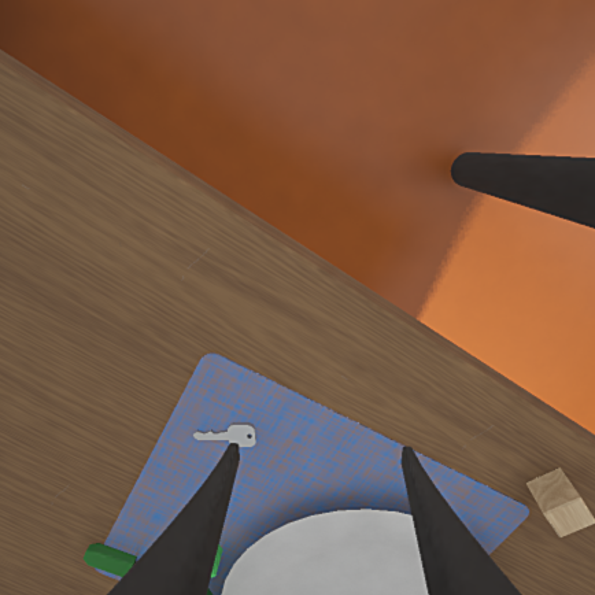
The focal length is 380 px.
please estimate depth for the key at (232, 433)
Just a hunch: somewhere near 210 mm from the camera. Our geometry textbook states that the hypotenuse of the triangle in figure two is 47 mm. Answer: 293 mm.
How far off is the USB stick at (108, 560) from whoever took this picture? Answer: 345 mm.
